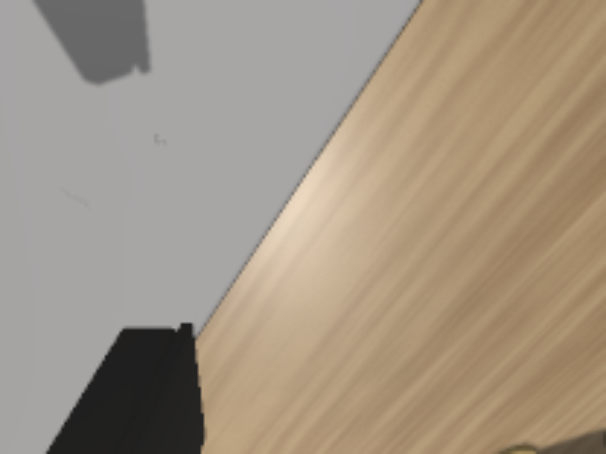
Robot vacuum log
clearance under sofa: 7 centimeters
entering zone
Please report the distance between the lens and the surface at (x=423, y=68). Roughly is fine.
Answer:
14 centimeters
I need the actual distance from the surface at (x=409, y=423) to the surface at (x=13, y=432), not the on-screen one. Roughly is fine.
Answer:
12 centimeters
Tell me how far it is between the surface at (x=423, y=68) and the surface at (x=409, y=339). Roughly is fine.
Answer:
9 centimeters
